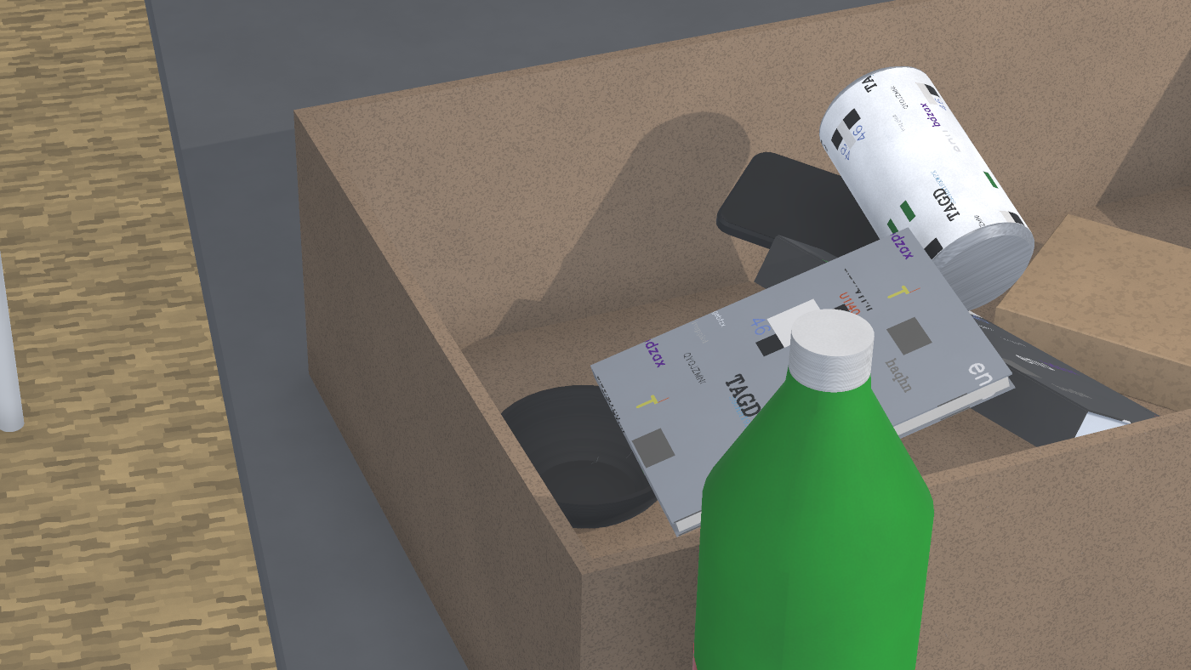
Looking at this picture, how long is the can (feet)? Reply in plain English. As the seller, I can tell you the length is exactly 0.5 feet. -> 0.5 feet end to end.
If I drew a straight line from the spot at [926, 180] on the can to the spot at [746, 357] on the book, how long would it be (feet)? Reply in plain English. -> I get 0.5 feet.
